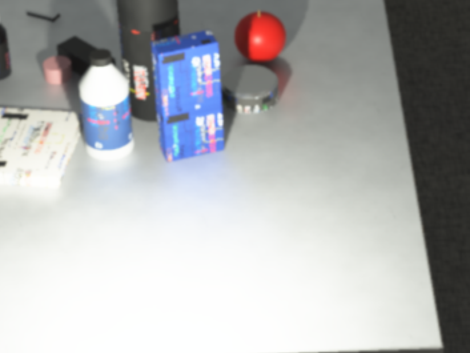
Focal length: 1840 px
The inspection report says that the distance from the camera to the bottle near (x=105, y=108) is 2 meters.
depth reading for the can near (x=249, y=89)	2.1 meters
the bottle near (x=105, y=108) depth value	2 meters
